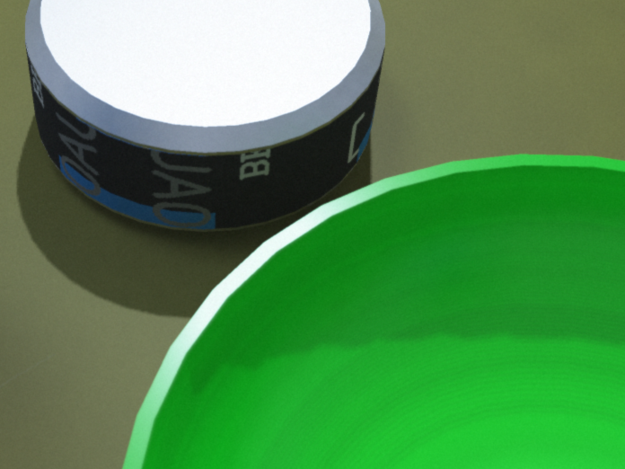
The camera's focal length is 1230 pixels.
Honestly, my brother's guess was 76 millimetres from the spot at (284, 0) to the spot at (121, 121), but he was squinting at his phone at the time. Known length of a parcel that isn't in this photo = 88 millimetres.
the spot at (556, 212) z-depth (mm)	257
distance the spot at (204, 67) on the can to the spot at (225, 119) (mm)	17
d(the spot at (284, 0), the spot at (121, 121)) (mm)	53
